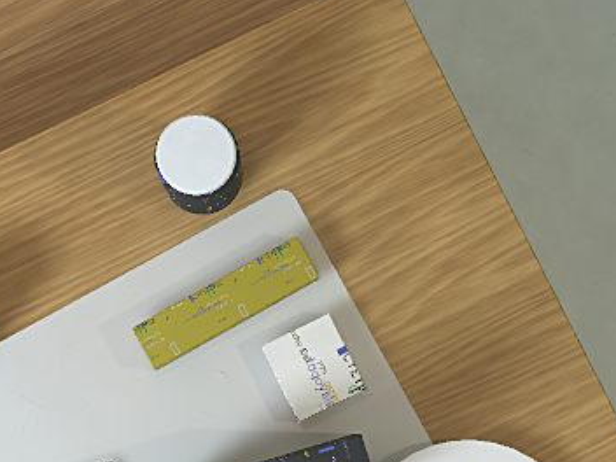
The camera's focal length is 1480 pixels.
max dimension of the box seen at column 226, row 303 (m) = 0.2
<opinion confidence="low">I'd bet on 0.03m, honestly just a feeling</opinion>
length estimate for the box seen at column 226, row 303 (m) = 0.2
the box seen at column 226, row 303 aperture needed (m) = 0.05
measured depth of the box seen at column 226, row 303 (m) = 1.54
